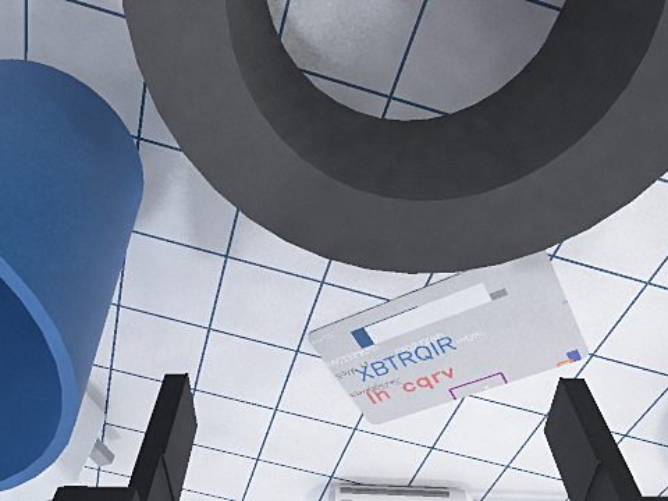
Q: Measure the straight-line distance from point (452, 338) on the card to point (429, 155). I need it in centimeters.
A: 8.5 cm.
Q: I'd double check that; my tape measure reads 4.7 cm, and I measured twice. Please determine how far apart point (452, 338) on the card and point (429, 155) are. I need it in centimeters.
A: 4.7 cm.
